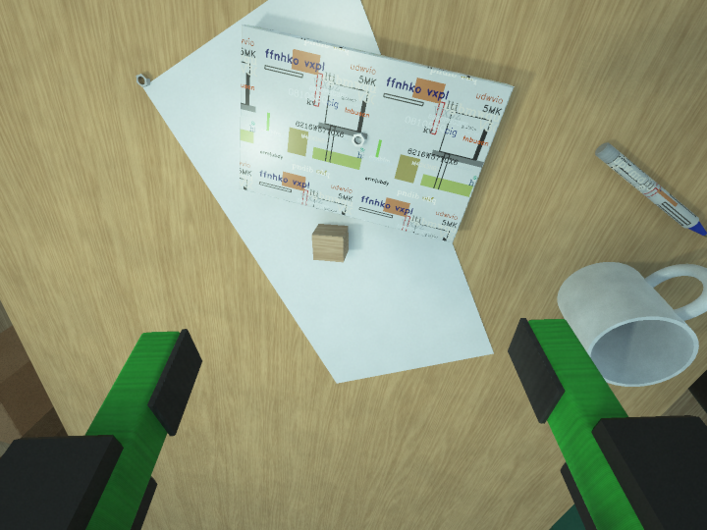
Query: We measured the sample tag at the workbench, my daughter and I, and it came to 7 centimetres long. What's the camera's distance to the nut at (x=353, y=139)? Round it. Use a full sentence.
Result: In camera coordinates, the nut at (x=353, y=139) has a depth of 29 centimetres.
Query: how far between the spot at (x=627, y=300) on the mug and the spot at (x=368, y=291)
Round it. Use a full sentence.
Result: Between the spot at (x=627, y=300) on the mug and the spot at (x=368, y=291), the distance is 23 centimetres.
